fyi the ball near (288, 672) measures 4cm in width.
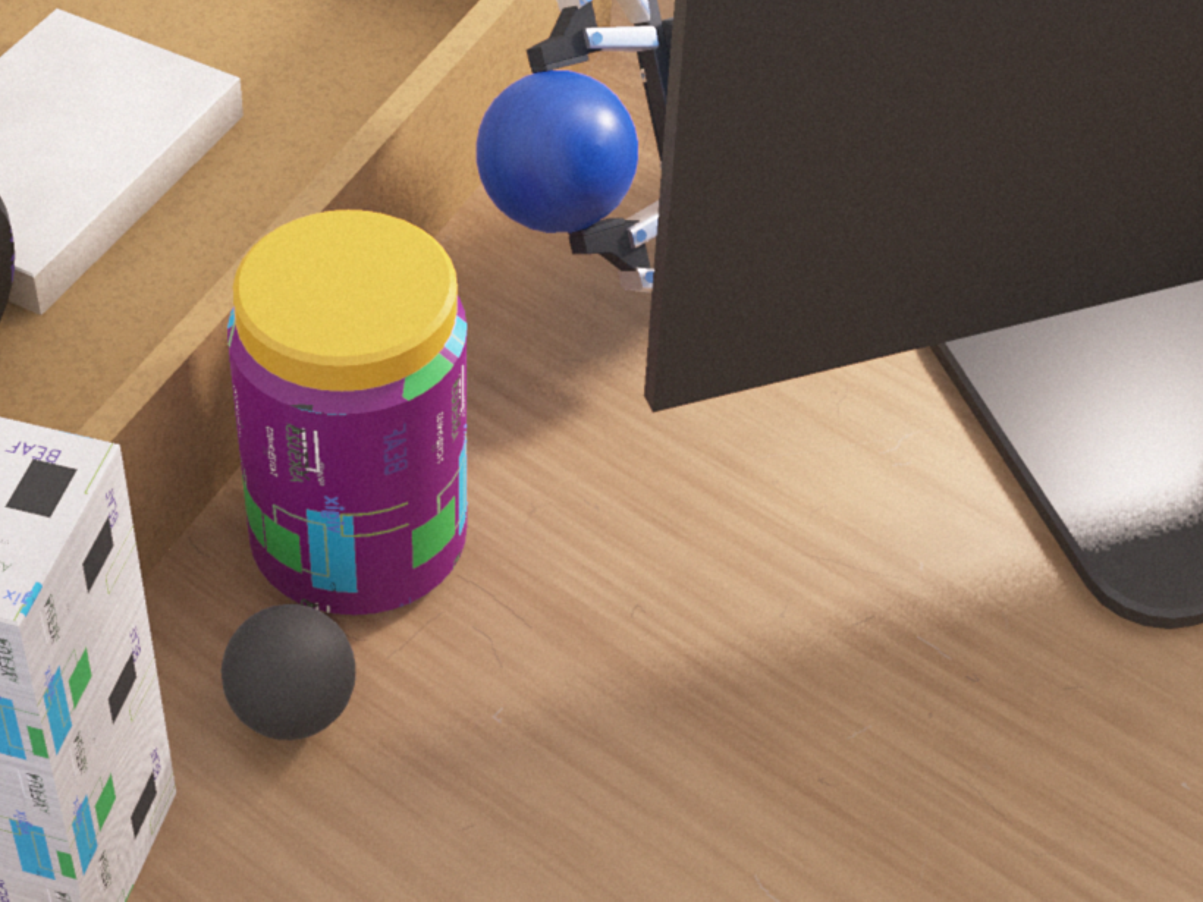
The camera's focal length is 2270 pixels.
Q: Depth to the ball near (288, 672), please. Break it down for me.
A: Physical size ≈ 4.0 cm (from the question)
Edge pixels: (222, 672), (355, 672)
Apparent size = 355 - 222 = 133 px
Depth = focal length * physical size / apparent size = 2270 * 4.0 / 133 = 68.3 cm
